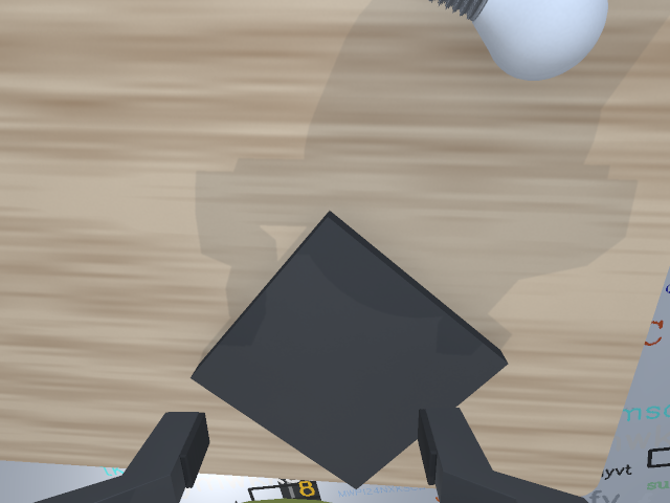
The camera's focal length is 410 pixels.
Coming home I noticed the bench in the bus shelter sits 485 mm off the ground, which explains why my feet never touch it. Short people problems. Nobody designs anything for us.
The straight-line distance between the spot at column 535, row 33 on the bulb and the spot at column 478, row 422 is 128 mm.
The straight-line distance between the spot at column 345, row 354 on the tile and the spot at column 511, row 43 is 99 mm.
